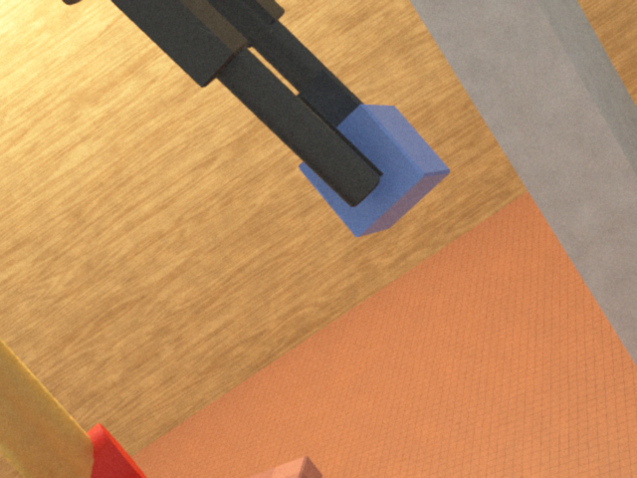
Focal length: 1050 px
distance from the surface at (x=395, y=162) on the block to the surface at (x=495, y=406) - 2.27 metres.
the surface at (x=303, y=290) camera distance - 3.46 metres.
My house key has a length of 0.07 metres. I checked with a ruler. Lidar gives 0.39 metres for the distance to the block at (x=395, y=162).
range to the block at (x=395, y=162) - 0.39 metres.
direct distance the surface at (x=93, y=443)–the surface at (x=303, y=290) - 2.48 metres.
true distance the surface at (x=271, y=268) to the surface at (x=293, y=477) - 2.44 metres.
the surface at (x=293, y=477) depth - 0.96 metres.
